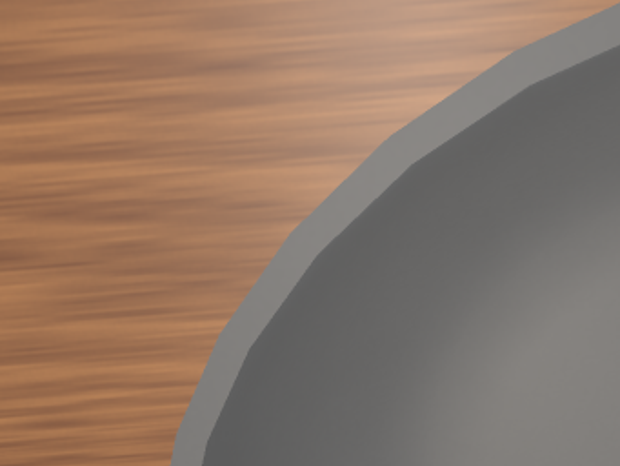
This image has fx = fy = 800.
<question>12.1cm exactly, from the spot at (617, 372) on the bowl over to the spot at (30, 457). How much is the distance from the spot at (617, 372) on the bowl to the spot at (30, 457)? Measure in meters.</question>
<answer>It comes to 0.121 m.</answer>
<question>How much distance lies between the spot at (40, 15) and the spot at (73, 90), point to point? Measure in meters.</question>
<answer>Straight line: 0.012 m.</answer>
